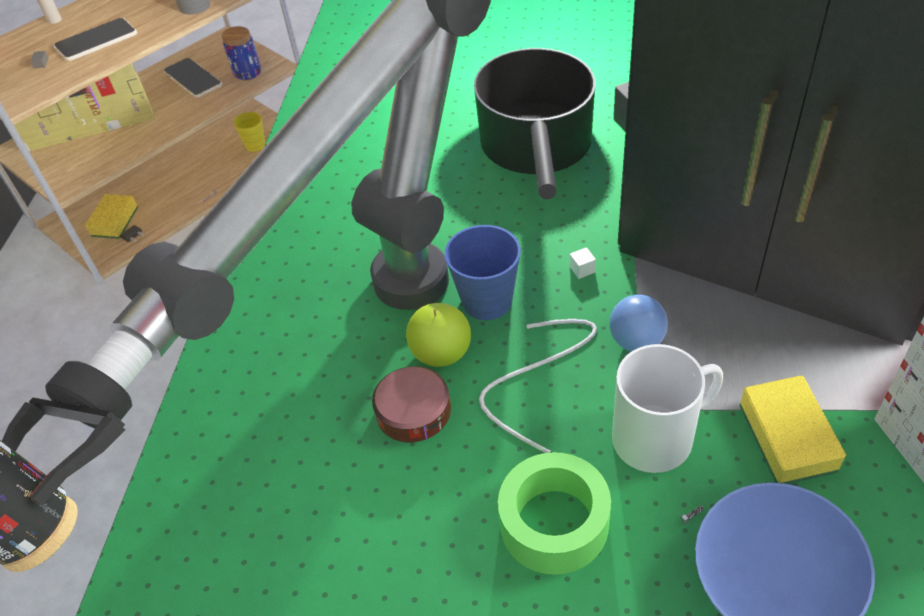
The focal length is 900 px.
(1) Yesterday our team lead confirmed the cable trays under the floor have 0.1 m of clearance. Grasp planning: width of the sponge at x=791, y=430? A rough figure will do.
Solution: 0.08 m.
